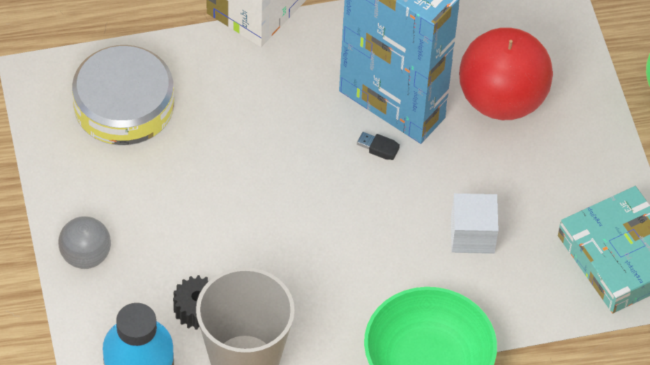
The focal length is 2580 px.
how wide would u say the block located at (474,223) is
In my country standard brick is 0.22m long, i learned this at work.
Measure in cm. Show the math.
Distance ≈ 208.7 cm
Endpoints: (451, 223), (497, 223)
Span in pixels = 497 - 451 = 46 px
True span = distance · span in pixels / focal length = 208.7 · 46 / 2580 = 3.7 cm
